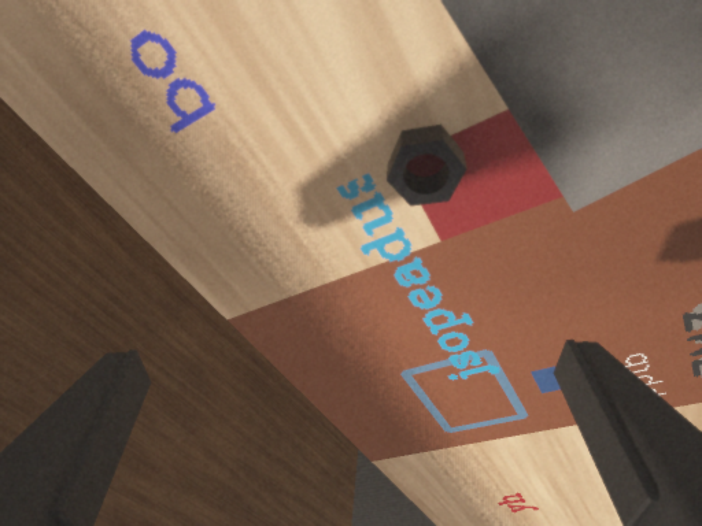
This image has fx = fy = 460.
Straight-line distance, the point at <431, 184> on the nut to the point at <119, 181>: 84 millimetres.
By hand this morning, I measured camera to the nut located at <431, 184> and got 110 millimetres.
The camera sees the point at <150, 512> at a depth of 305 millimetres.
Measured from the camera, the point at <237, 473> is 384 millimetres away.
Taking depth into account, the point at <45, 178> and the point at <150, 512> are 239 millimetres apart.
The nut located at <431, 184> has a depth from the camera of 110 millimetres.
